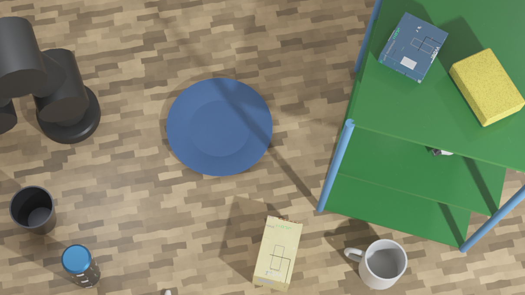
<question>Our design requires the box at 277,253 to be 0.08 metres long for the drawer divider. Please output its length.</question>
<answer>The overall length of the box at 277,253 works out to 0.13 metres.</answer>
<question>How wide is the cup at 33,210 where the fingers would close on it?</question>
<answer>Edge to edge, the cup at 33,210 spans 0.09 metres.</answer>
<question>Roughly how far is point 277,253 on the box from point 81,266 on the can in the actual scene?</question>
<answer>The distance from point 277,253 on the box to point 81,266 on the can is 0.35 metres.</answer>
